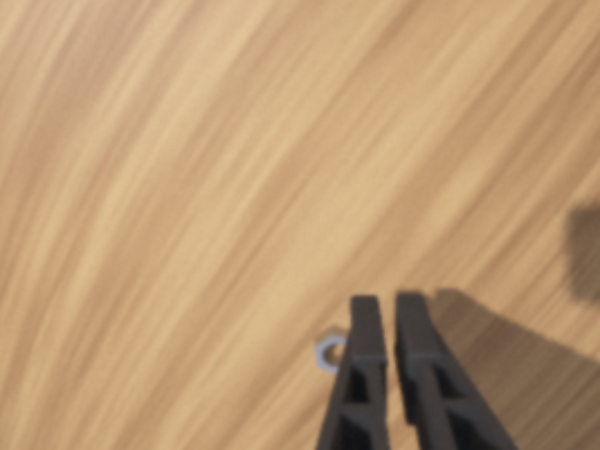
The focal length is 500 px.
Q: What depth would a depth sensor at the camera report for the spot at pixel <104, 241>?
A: approximately 14.8 centimeters
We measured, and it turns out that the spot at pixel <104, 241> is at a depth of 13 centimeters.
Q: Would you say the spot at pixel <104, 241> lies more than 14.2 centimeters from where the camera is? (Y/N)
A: N
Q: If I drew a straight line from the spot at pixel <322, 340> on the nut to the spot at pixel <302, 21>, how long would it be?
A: approximately 8 centimeters
